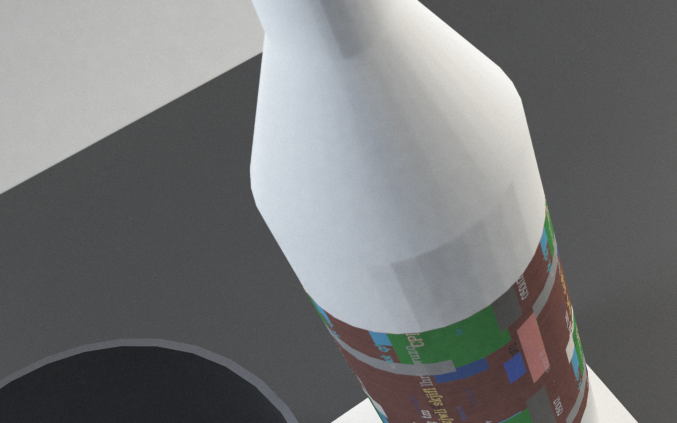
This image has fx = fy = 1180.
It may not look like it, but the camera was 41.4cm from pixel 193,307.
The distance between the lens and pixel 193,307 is 41.4cm.
